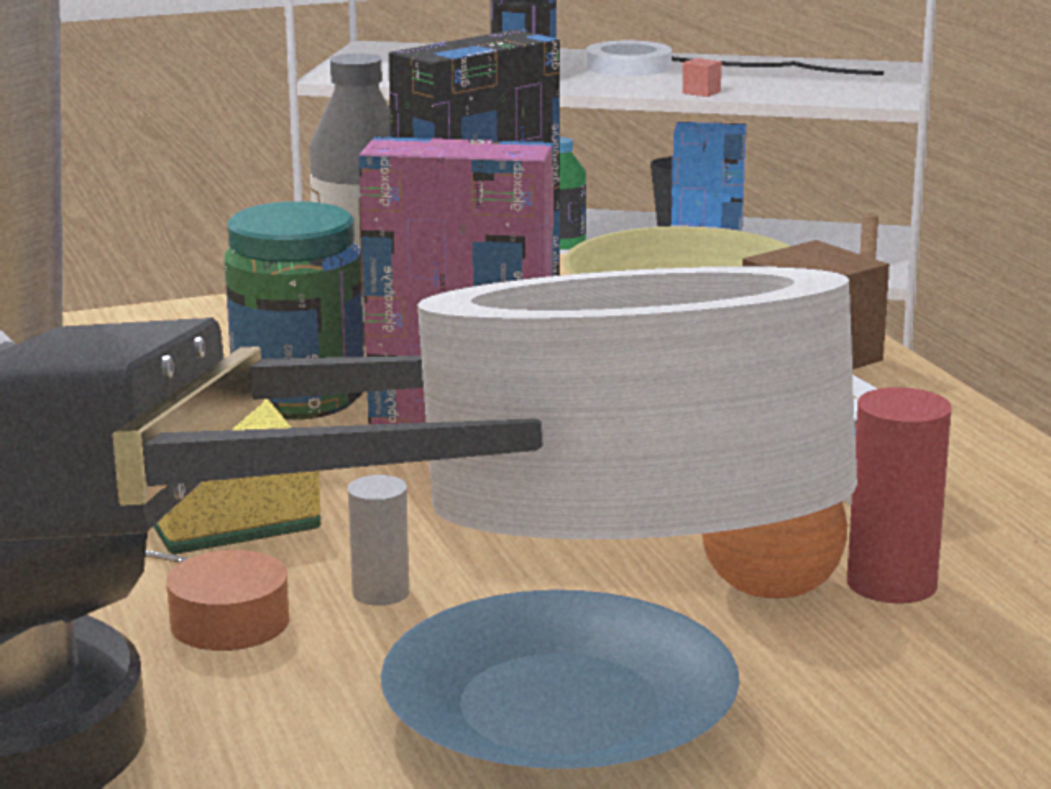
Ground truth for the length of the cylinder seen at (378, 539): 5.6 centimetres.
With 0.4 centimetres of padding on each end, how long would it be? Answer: 6.4 centimetres
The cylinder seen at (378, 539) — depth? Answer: roughly 86 centimetres
